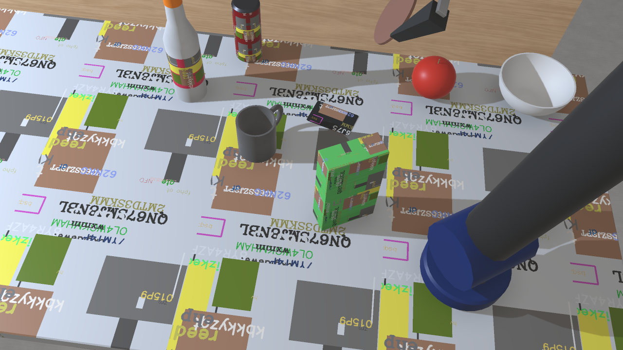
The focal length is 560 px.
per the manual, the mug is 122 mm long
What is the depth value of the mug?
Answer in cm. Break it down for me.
Physical size: about 12.2 cm (as stated)
Edges: (259, 105), (259, 162)
Size in pixels = 162 - 105 = 57 px
Distance = focal length * physical size / size in pixels = 560 * 12.2 / 57 = 119.9 cm
